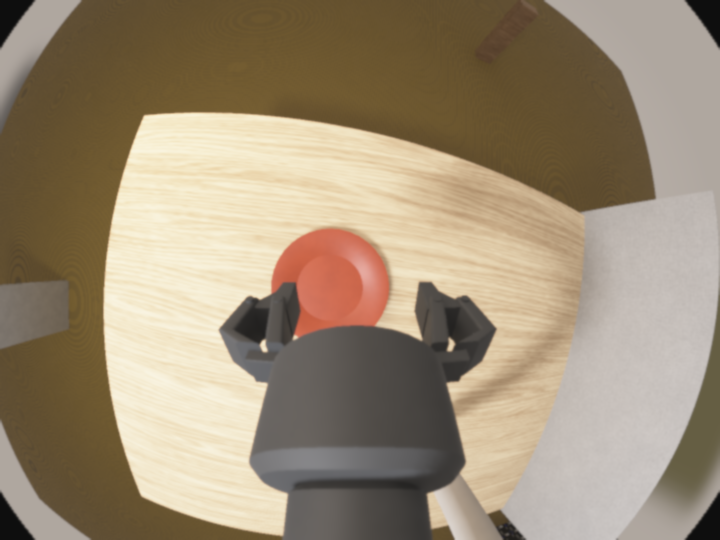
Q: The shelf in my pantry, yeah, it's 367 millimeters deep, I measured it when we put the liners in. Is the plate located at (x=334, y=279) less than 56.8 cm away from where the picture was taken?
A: yes
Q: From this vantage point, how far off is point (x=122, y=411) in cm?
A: 34
